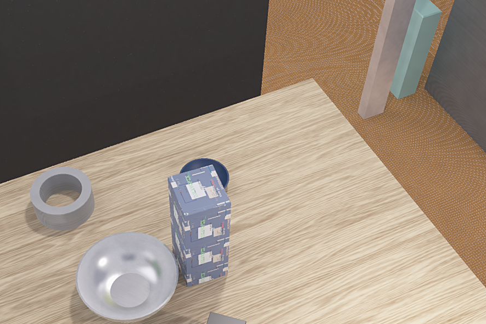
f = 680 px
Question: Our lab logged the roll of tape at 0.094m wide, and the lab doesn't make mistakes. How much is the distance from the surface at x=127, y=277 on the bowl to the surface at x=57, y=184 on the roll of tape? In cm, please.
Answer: 21

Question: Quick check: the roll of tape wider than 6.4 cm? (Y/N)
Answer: Y

